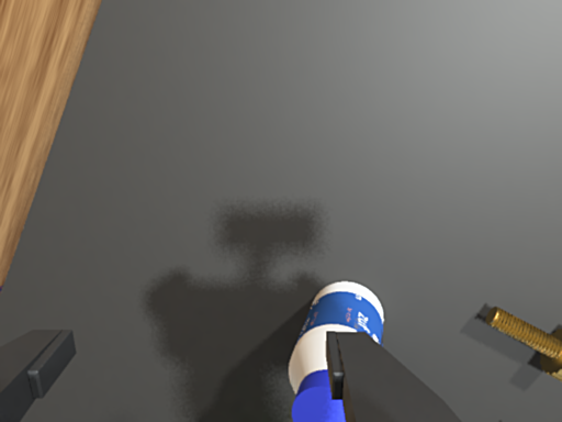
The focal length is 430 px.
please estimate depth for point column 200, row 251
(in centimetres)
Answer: 29.6 centimetres
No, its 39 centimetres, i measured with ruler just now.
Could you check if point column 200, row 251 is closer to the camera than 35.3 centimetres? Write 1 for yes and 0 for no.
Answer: 0
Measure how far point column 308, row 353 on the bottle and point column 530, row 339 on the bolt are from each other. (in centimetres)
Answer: 16.7 centimetres
